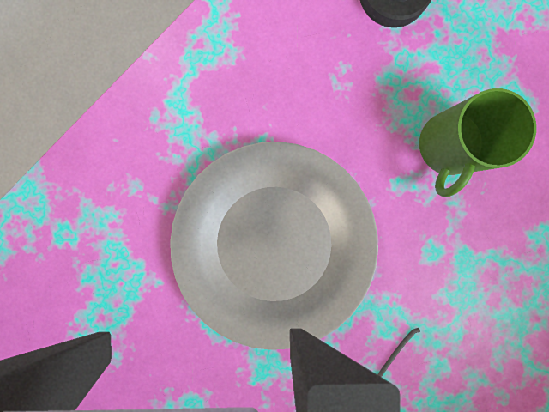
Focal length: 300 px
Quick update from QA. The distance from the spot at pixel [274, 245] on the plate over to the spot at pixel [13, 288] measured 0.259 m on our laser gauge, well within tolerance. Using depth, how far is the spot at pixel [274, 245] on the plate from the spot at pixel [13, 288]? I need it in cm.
25.9
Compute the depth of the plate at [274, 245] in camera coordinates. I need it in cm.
29.7
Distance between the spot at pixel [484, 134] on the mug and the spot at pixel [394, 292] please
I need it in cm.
17.8
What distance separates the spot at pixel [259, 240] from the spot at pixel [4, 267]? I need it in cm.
25.1
